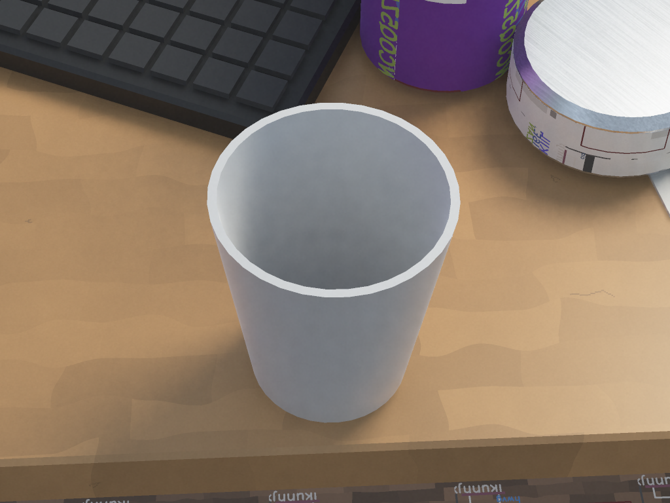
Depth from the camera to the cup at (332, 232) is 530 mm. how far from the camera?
530 mm
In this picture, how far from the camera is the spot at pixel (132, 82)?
599 mm
